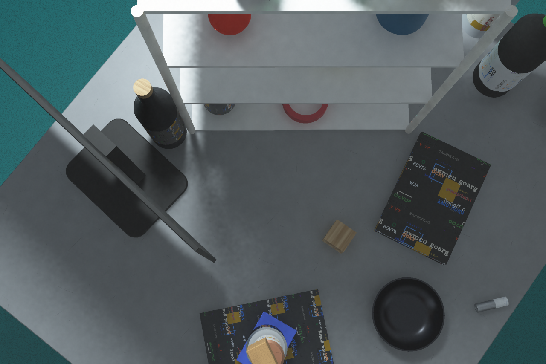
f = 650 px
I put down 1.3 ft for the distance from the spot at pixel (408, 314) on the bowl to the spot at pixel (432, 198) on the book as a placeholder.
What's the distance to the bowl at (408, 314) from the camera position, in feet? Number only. 4.3
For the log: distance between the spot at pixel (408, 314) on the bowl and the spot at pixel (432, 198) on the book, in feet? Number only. 0.8
